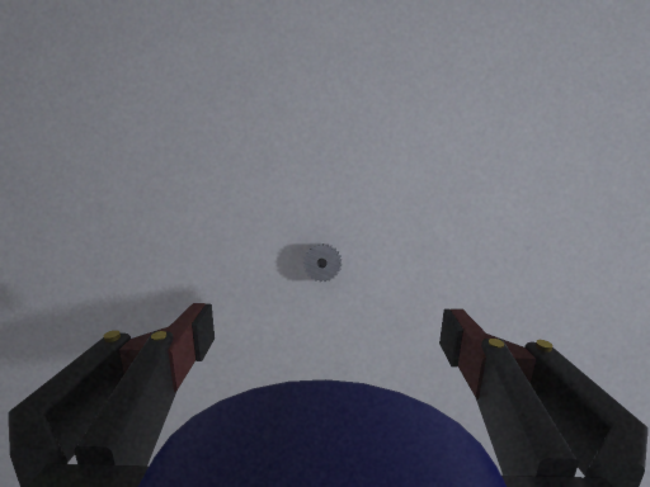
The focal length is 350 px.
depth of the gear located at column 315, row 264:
21.7 centimetres
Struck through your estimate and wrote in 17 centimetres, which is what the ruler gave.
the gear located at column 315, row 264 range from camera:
17 centimetres
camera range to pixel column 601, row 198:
16.3 centimetres
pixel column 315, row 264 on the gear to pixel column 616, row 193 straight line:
14.3 centimetres
